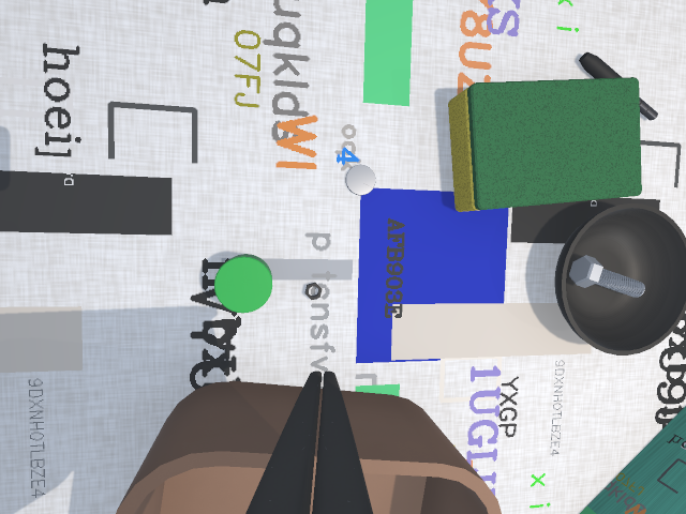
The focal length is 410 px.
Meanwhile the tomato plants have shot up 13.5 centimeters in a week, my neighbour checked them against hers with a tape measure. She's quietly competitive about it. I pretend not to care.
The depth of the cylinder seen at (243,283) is 22.9 centimeters.
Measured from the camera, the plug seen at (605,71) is 27.7 centimeters away.
